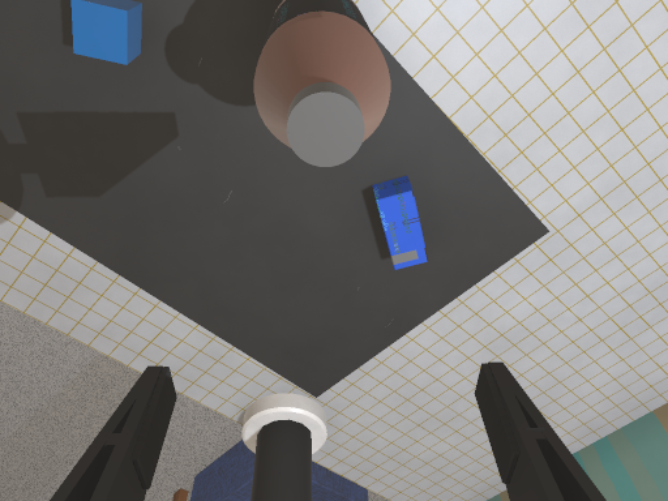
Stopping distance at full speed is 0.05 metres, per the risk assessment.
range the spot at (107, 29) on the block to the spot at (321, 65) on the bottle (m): 0.17
